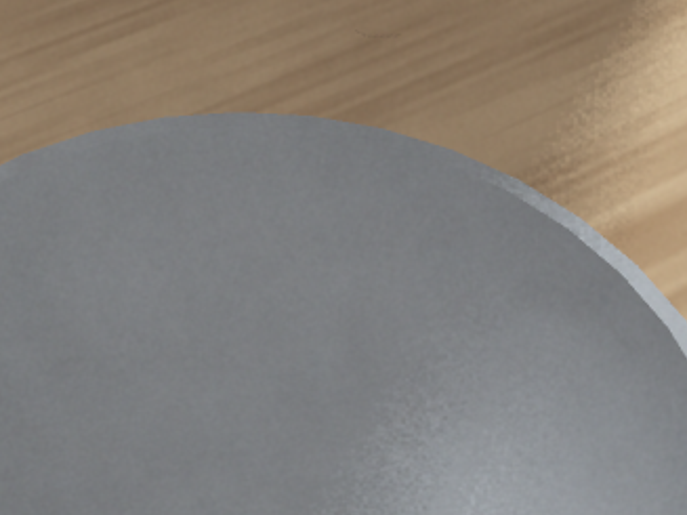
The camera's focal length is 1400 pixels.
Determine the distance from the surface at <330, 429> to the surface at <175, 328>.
2.9 cm
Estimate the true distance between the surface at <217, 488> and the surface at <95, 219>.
4.6 cm
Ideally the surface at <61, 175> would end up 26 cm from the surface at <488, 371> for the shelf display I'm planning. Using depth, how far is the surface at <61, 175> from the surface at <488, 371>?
6.9 cm
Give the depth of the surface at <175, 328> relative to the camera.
21.1 cm
